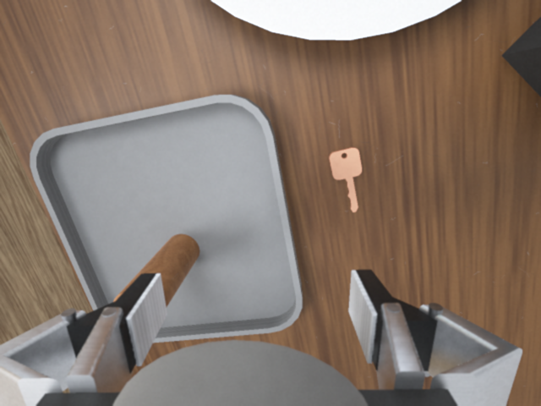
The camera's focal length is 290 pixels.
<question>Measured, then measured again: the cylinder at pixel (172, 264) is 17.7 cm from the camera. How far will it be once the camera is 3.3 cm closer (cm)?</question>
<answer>14.4 cm</answer>
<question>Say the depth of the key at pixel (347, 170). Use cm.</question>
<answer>18.5 cm</answer>
